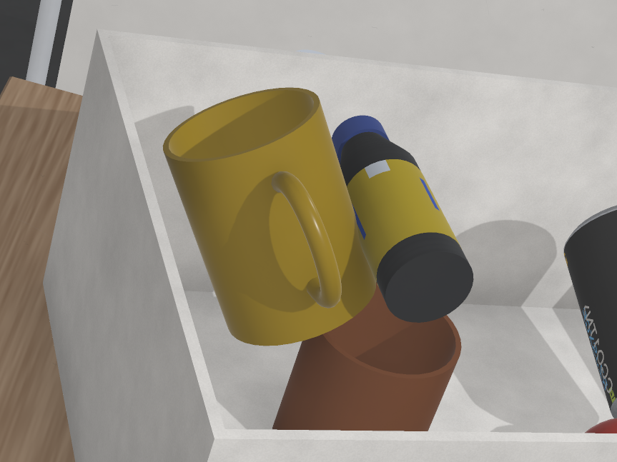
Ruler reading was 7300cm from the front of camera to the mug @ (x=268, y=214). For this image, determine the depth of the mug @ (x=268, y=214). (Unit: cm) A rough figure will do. About 70cm, going by the photo. Is 7300cm a typo?
